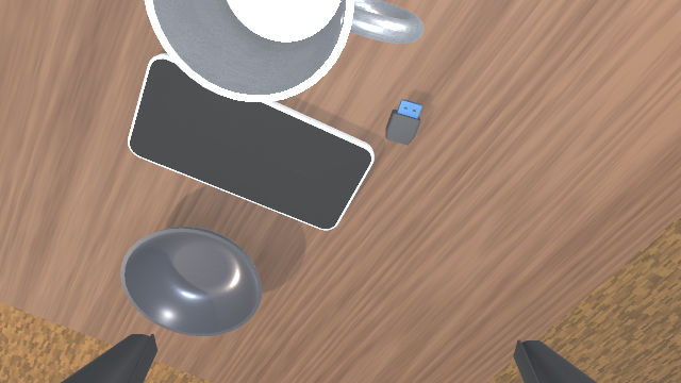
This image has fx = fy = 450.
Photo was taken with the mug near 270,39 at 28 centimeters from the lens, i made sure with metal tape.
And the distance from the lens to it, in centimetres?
28 centimeters
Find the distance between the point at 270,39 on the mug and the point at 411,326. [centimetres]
around 27 centimeters
